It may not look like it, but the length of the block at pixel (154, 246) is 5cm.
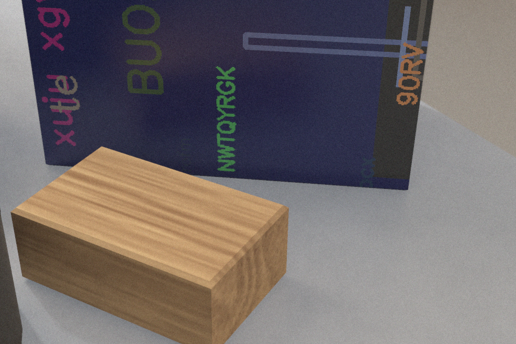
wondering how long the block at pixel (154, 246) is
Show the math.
Real size = 5.0 cm (as stated)
So the length is 5.0 cm.
